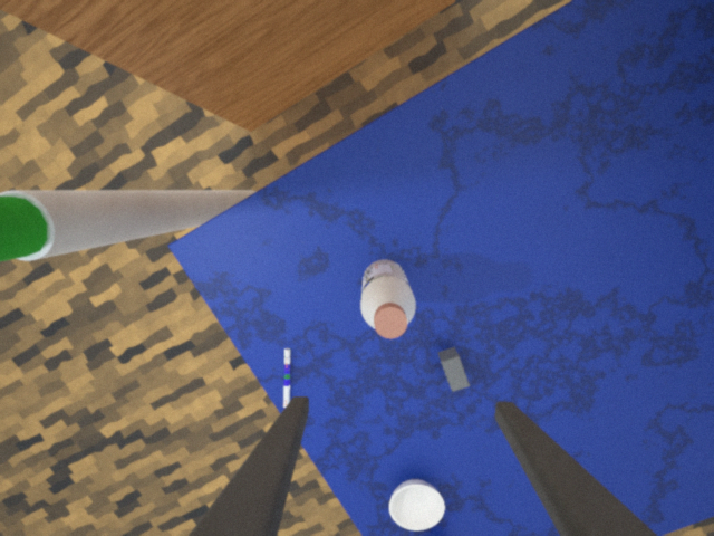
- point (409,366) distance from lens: 49cm.
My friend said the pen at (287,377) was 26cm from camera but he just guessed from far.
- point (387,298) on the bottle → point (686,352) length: 44cm.
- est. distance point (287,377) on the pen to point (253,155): 103cm.
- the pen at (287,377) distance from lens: 50cm.
